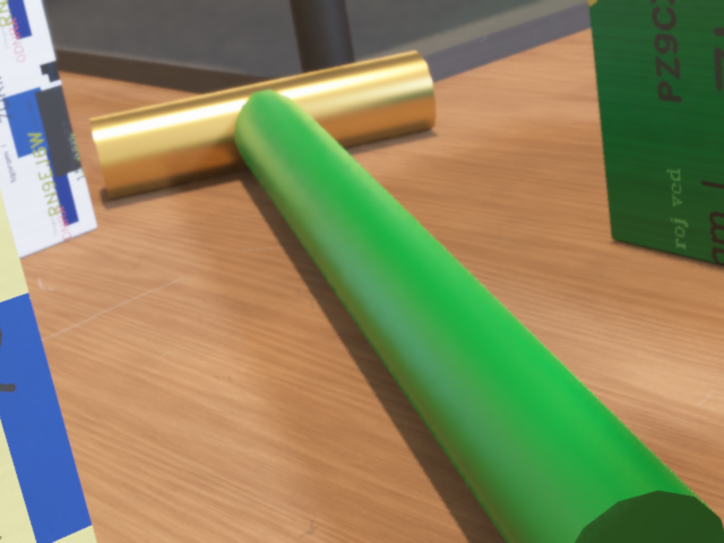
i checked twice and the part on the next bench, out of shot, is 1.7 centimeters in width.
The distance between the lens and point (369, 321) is 26 centimeters.
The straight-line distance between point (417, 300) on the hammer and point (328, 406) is 3 centimeters.
